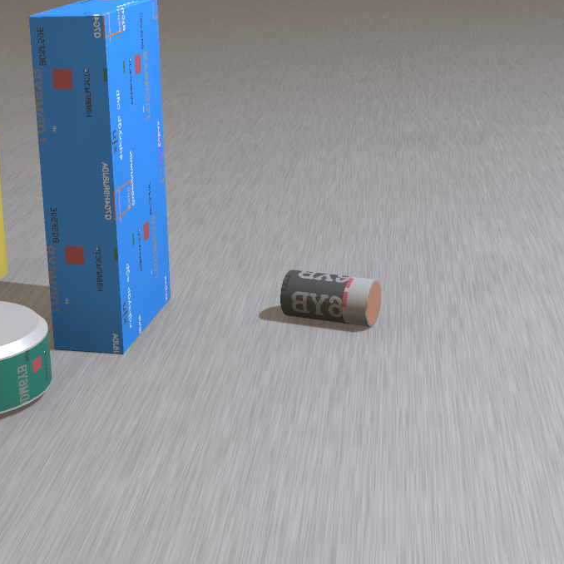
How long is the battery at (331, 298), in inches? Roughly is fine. About 2 inches.
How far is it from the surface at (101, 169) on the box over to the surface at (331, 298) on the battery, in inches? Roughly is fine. Somewhere around 6 inches.
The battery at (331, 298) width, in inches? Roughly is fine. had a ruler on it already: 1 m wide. About 1 inch, going by the photo. Is 1 m a typo?
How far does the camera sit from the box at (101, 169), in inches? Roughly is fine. Around 24 inches.
